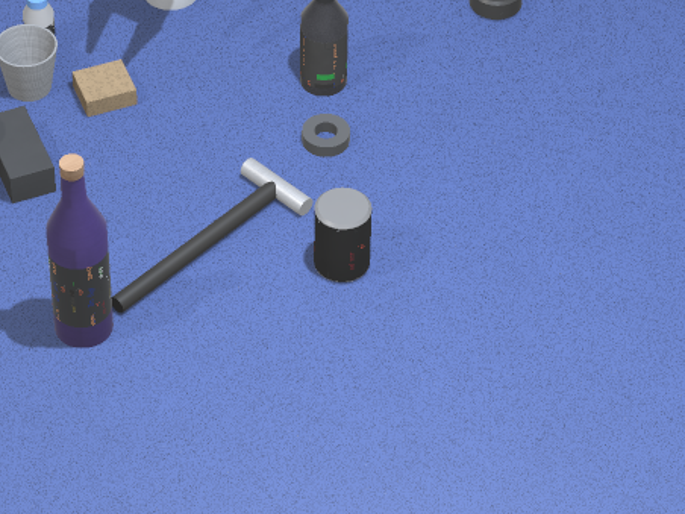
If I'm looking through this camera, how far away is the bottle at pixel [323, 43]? 3.87 metres
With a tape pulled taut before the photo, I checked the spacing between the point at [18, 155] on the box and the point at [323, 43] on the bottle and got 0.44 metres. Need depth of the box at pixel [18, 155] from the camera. 3.75 metres
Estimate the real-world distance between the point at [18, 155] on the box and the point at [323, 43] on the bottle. 0.44 metres
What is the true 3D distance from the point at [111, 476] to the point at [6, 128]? 0.58 metres
